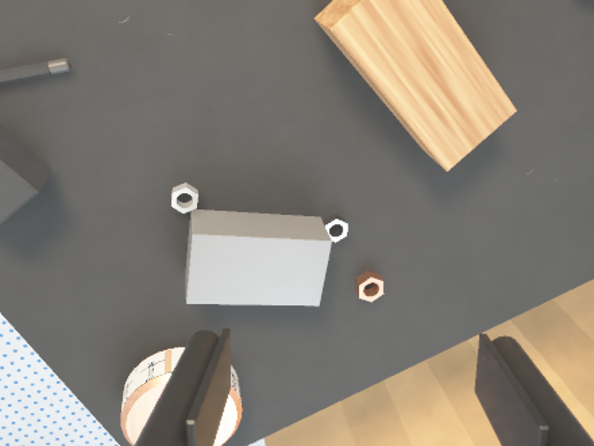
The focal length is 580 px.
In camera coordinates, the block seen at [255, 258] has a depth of 14.6 inches.
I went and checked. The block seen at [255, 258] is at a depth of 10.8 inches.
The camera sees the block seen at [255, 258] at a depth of 10.8 inches.
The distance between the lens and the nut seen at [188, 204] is 11.1 inches.
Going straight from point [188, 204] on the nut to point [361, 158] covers 3.5 inches.
